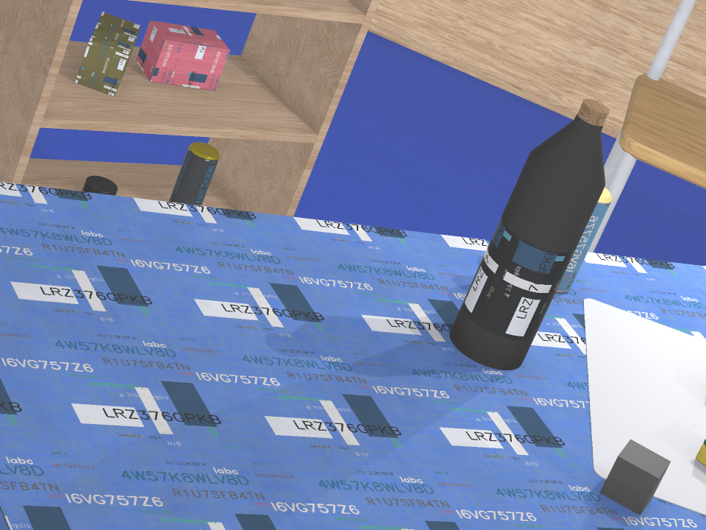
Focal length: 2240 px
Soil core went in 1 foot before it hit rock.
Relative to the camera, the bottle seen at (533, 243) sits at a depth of 8 feet.
